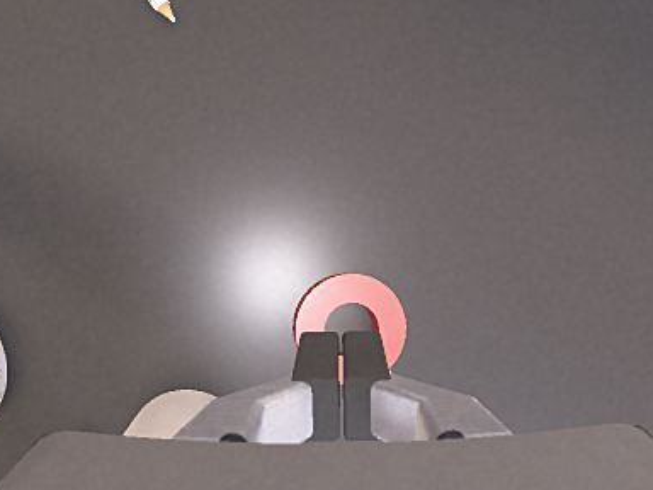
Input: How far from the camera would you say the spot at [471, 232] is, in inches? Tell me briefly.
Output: Looks like 13.5 inches.
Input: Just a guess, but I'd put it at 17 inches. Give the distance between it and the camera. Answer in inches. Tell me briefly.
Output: About 13.5 inches.
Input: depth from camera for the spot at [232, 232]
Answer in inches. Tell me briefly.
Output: Around 12.7 inches.
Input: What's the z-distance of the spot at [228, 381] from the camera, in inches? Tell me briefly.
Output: Estimated at 12.5 inches.
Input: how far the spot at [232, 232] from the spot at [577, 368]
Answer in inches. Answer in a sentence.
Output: I get 9.9 inches.
